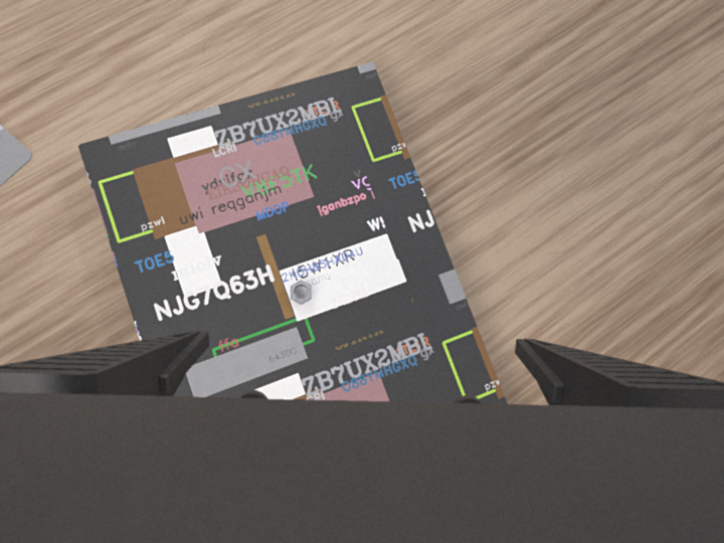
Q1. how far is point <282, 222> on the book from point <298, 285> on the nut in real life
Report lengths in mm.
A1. 31

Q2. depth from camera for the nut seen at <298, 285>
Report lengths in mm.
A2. 211

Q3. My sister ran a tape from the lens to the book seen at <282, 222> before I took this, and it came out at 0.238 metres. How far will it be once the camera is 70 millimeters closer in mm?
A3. 168

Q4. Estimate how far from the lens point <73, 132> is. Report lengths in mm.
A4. 252

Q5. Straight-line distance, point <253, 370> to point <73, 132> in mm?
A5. 161

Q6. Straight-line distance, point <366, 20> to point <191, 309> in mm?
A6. 196

